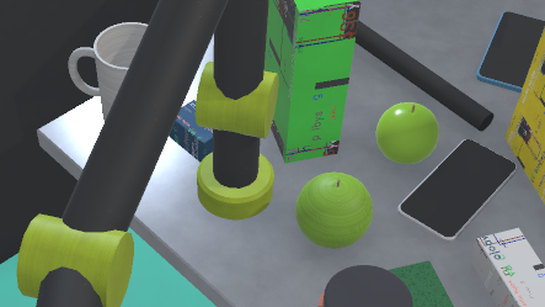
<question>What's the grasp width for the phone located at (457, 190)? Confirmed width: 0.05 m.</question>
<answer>0.05 m wide.</answer>
